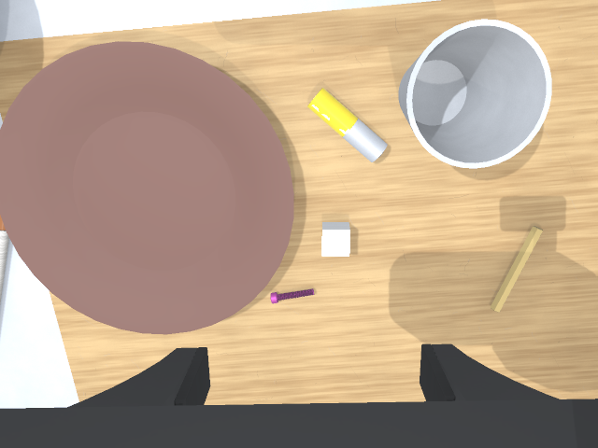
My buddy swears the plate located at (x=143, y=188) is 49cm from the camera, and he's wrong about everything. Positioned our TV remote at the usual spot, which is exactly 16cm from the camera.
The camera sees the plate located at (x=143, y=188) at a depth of 38cm.
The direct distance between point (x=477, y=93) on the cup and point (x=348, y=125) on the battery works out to 9.4cm.
